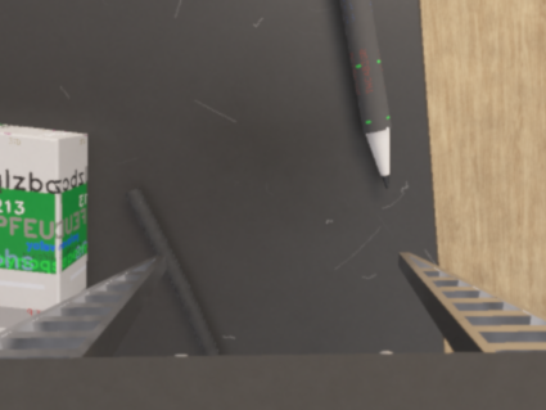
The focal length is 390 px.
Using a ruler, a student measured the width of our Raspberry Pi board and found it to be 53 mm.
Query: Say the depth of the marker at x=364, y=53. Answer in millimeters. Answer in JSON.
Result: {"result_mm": 153}
